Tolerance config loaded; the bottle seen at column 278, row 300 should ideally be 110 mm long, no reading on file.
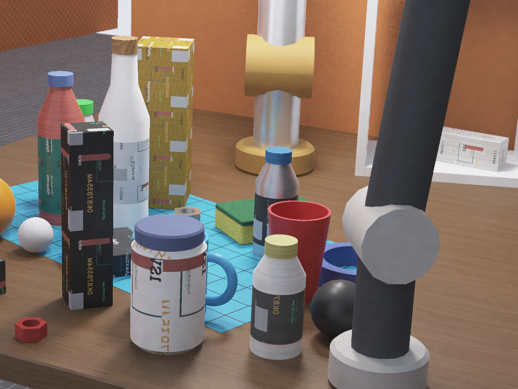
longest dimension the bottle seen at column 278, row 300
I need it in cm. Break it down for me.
Depth ≈ 101.3 cm
Edge pixels: (275, 359), (281, 234)
Size in pixels = √((281 − 275)² + (359 − 234)²) = 125 px
Focal length ≈ 1110 px
Real size = depth × size in pixels ÷ focal length = 101.3 × 125 ÷ 1110 = 11.4 cm
